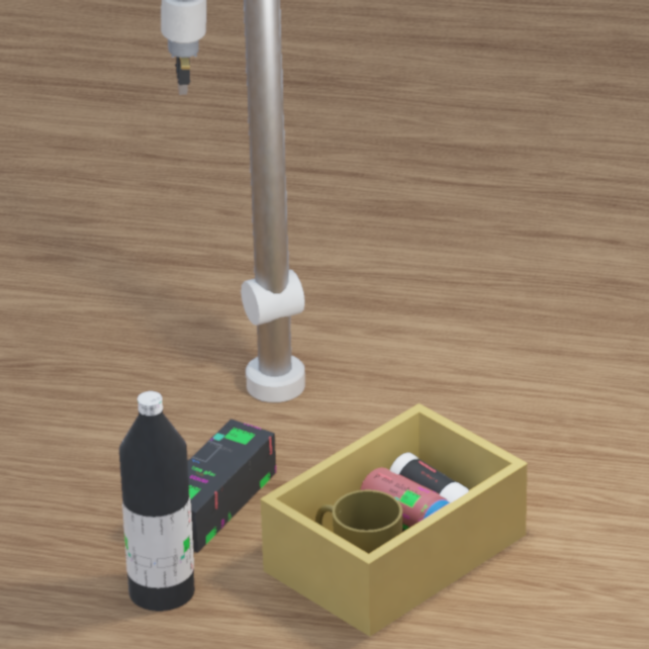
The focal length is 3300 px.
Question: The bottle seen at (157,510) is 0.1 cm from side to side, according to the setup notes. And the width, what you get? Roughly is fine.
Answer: About 0.1 m, going by the photo. Is 0.1 cm a typo?

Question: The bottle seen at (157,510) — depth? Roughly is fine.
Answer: Somewhere near 4.2 m.

